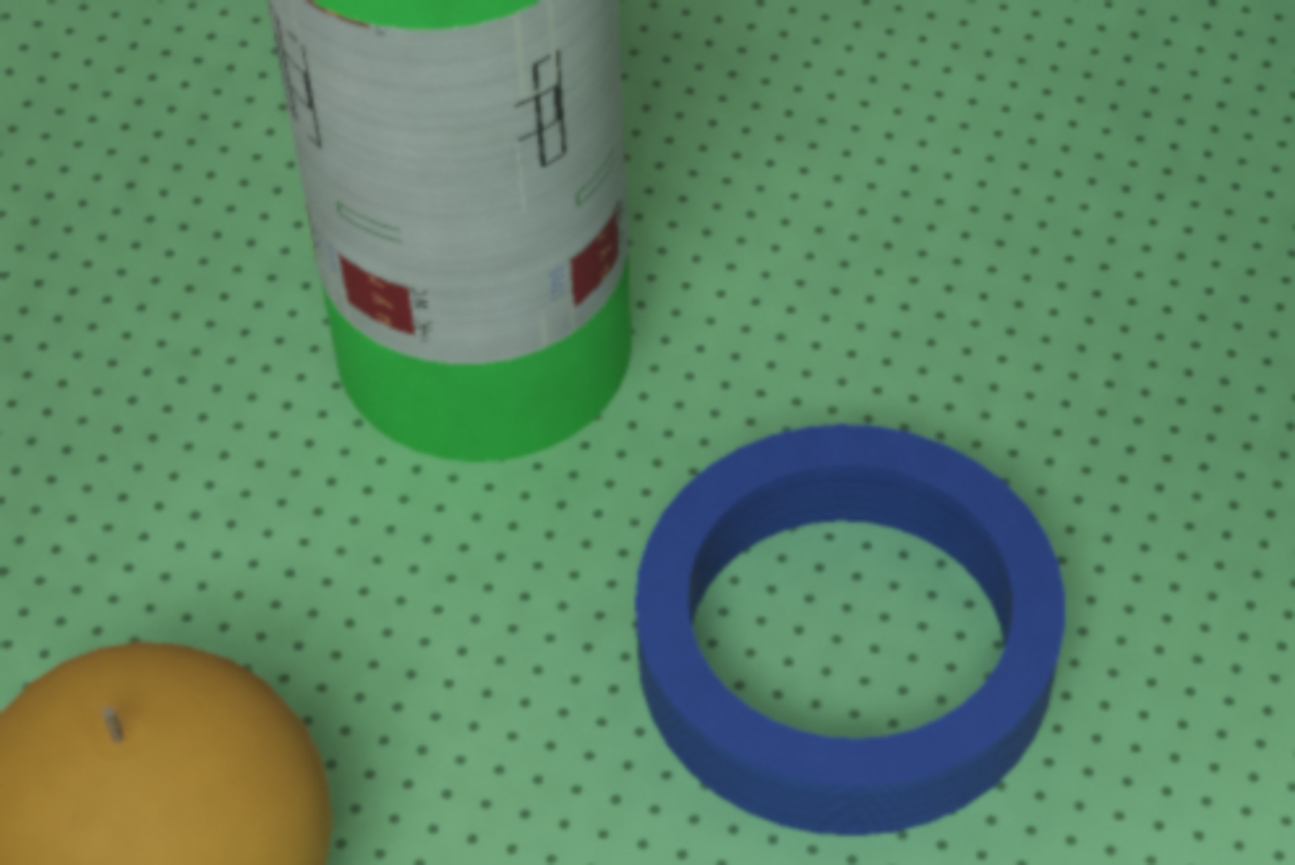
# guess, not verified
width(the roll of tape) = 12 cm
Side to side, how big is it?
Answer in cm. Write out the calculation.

Depth: about 63.9 cm
Endpoints: (638, 629), (1063, 629)
Apparent size = 1063 - 638 = 425 px
Focal length: about 2760 px
True size = depth * apparent size / focal length = 63.9 * 425 / 2760 = 9.8 cm
